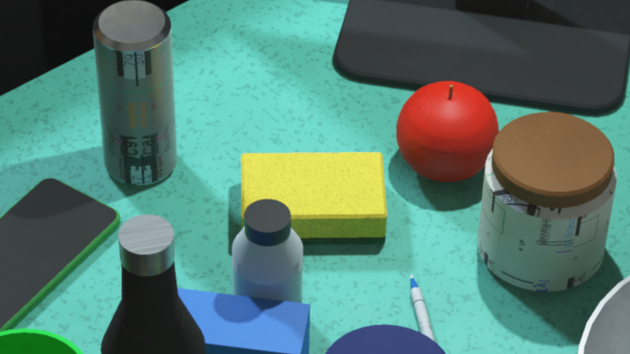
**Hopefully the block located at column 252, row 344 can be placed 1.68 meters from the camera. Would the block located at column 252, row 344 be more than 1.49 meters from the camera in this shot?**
No

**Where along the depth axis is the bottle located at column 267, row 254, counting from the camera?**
1.27 meters

